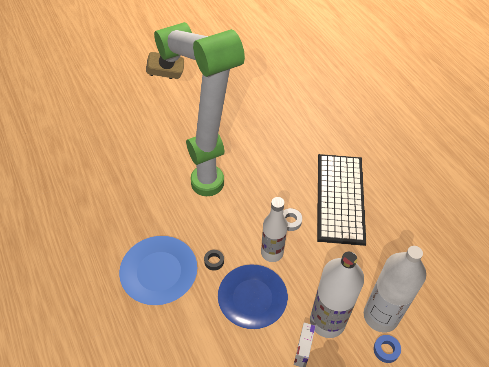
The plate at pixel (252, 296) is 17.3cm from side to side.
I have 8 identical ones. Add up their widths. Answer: 138.4cm
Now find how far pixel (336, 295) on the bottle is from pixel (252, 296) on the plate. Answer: ~29.5cm
